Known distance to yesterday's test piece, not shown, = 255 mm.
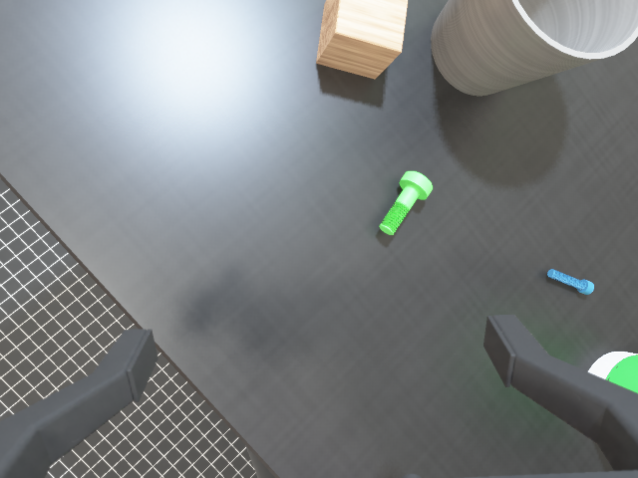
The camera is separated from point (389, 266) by 288 mm.
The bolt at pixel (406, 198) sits 279 mm from the camera.
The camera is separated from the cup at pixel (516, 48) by 240 mm.
